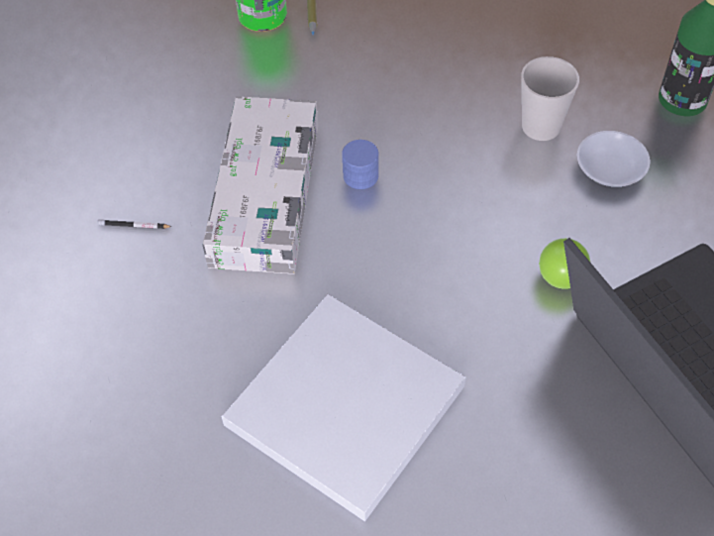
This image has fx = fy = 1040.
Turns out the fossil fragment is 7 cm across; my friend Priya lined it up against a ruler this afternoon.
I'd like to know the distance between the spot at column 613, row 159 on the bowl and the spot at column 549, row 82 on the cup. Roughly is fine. 14 cm
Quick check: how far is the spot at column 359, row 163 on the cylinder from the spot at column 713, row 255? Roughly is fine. 46 cm
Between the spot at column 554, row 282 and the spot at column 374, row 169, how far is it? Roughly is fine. 28 cm
